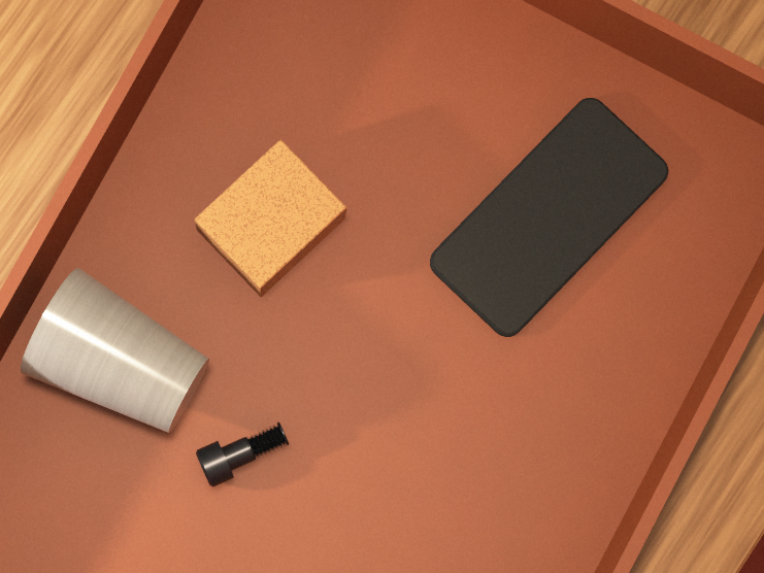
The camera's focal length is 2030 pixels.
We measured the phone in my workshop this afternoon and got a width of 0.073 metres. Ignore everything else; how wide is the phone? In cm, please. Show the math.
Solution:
True size: about 7.3 cm (as stated)
Answer: 7.3 cm
